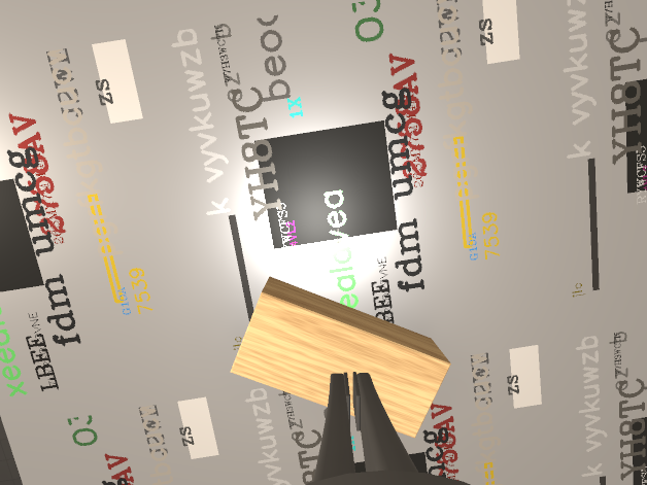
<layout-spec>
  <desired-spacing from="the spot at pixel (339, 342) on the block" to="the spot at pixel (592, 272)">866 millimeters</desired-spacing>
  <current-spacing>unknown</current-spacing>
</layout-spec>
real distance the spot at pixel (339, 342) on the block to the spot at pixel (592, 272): 145 millimeters
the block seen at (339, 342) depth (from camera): 162 millimeters
